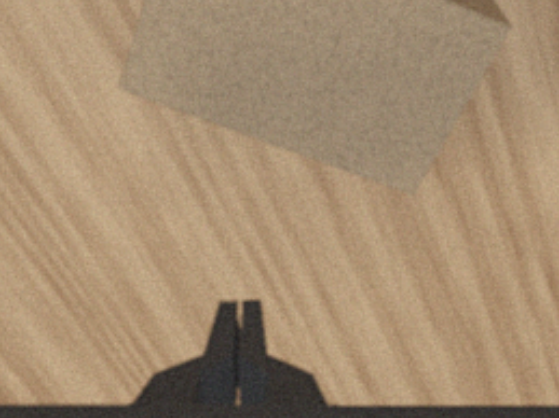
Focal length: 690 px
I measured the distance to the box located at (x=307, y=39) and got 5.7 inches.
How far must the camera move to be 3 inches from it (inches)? 2.7 inches
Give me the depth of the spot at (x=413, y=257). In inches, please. 8 inches
